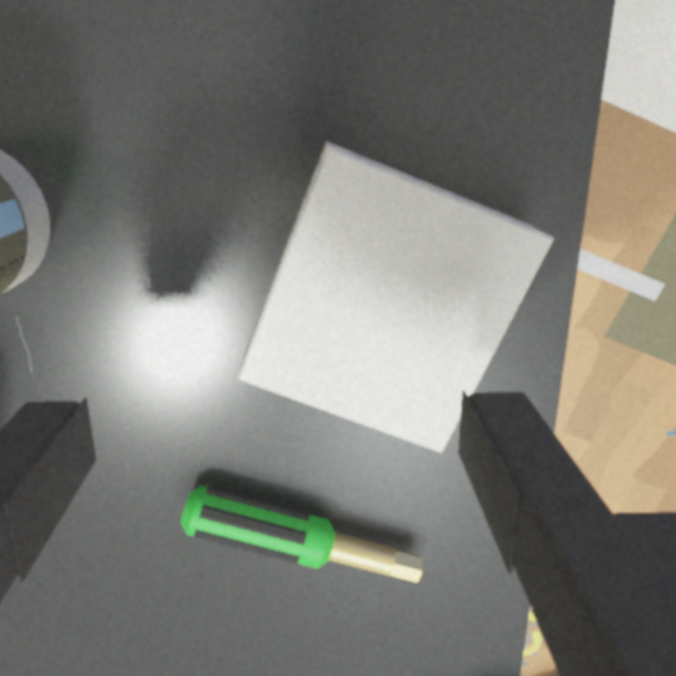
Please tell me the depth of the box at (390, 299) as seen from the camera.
6.6 inches.
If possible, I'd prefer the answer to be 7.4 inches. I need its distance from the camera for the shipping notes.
Approximately 6.6 inches.
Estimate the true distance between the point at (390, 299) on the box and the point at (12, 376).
Around 4.9 inches.
